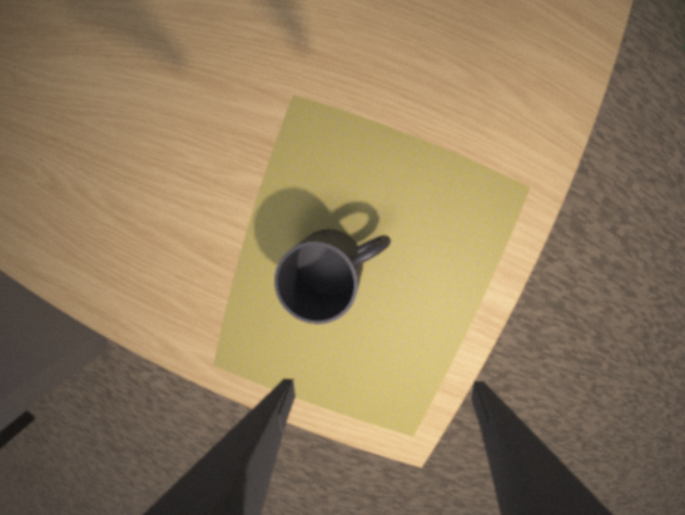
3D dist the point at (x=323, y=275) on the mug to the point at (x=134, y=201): 10.1 inches.
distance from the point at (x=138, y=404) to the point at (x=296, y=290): 66.7 inches.
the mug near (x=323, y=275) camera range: 16.7 inches.
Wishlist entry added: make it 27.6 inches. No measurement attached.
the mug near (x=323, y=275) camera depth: 16.7 inches.
